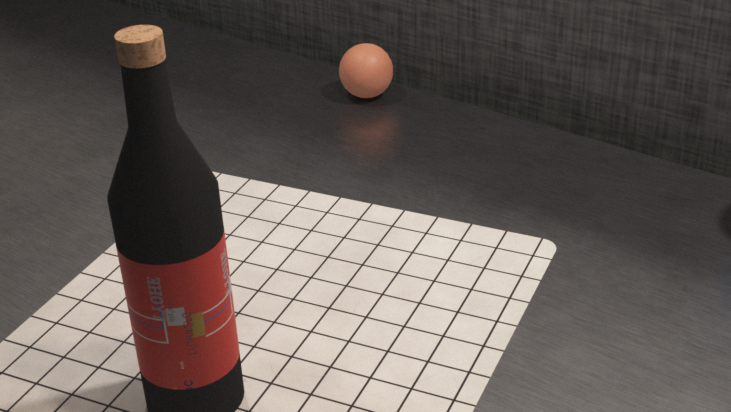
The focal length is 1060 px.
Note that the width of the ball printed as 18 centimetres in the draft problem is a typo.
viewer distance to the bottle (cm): 71
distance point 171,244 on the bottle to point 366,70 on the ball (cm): 56
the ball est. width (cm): 6
